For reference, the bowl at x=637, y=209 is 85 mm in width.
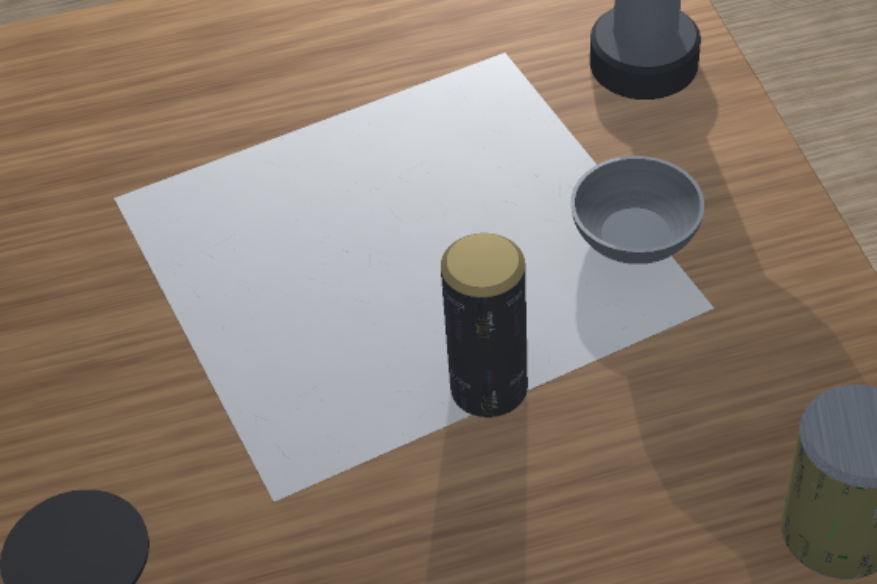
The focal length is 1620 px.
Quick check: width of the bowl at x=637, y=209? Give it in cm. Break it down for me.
True span = 8.5 cm (given)
No estimate is needed, so the answer is 8.5 cm.
